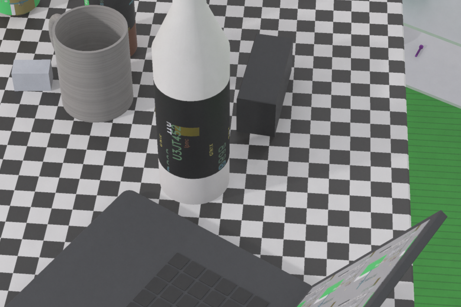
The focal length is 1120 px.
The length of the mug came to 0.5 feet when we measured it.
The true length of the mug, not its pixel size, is 0.5 feet.
